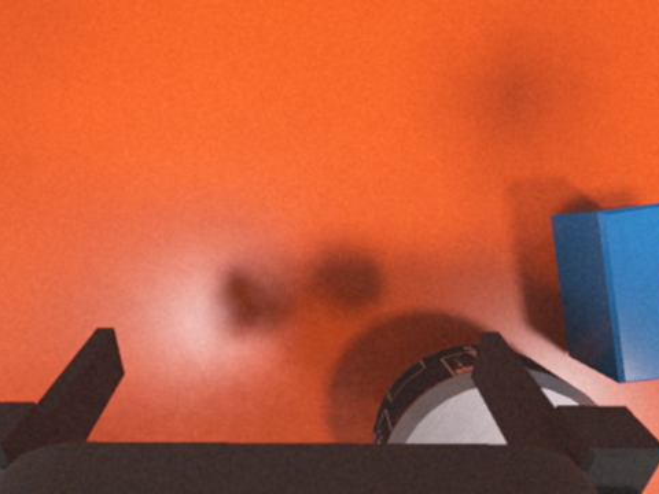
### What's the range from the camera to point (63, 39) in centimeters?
roughly 16.2 centimeters

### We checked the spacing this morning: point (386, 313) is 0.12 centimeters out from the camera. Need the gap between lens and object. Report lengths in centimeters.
It looks closer to 16.5 centimeters, so I'd double-check that 0.12 centimeters.

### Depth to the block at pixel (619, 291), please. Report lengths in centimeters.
roughly 13.3 centimeters

